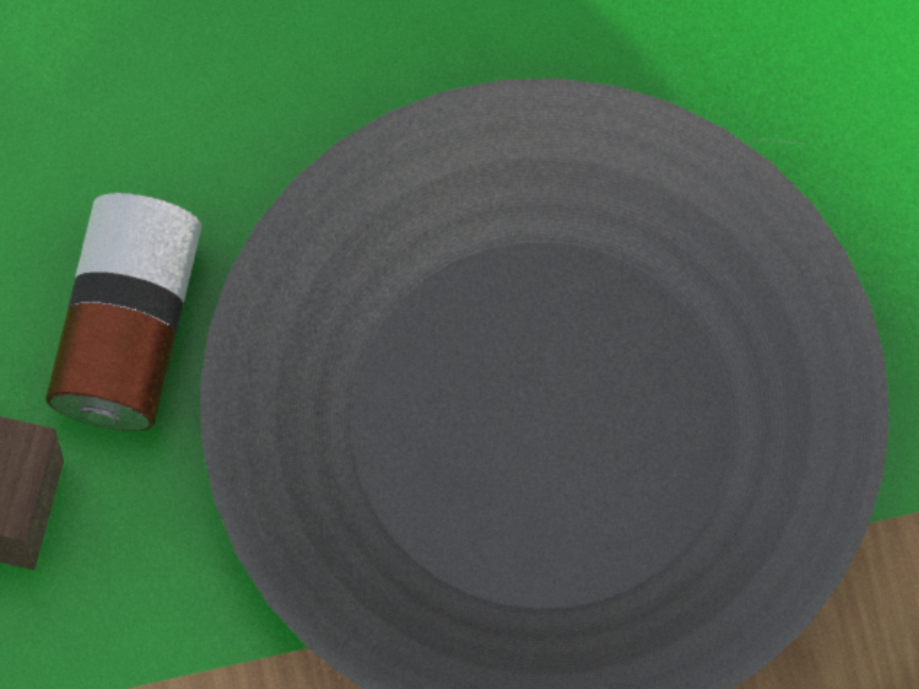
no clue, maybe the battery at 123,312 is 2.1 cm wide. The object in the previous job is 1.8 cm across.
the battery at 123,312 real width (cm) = 2.5
